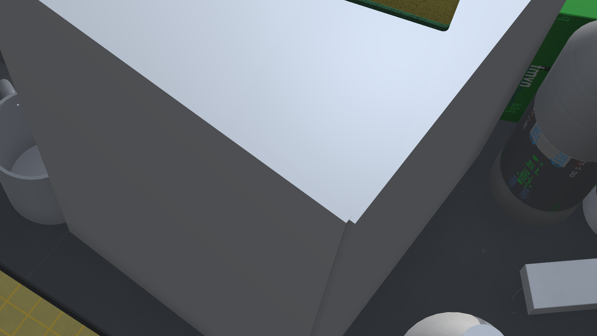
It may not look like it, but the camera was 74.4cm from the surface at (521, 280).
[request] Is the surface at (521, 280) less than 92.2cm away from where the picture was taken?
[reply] Yes
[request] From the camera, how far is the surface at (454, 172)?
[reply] ~66.9cm
